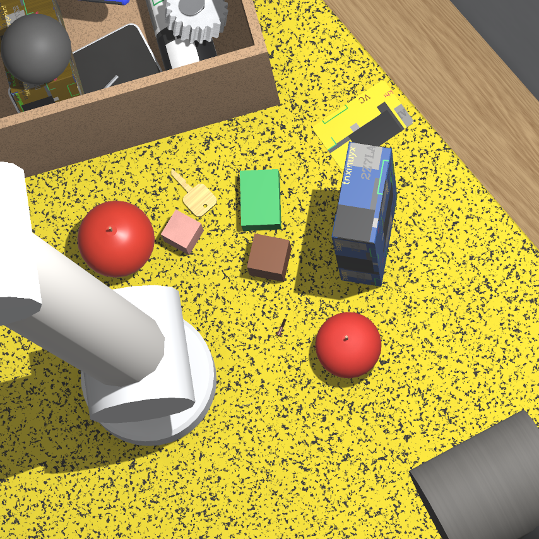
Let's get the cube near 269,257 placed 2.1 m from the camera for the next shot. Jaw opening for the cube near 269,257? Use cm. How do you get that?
Depth: about 260.3 cm
Edge pixels: (250, 253), (288, 261)
Size in pixels = sqrt((288 - 250)^2 + (261 - 253)^2) = 39 px
Focal length: about 2710 px
Actual size = depth * size in pixels / focal length = 260.3 * 39 / 2710 = 3.7 cm
